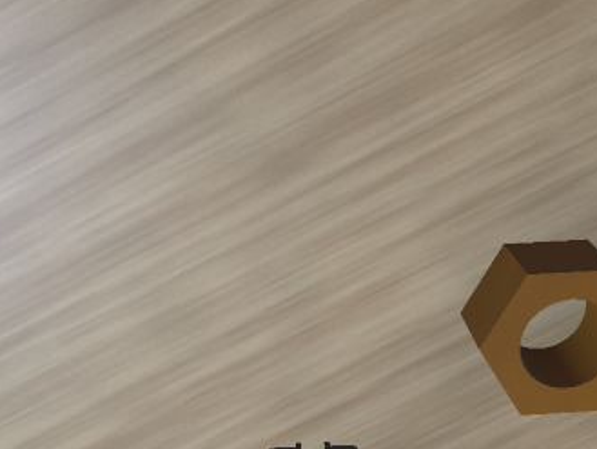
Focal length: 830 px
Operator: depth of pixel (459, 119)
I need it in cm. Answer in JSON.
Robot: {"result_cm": 20.5}
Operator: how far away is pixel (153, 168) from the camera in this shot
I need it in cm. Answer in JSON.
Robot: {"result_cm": 20.6}
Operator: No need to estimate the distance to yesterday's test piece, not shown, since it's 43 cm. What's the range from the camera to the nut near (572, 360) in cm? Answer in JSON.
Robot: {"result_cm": 21.9}
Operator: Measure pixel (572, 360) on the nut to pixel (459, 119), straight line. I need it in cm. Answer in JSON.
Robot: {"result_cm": 7.1}
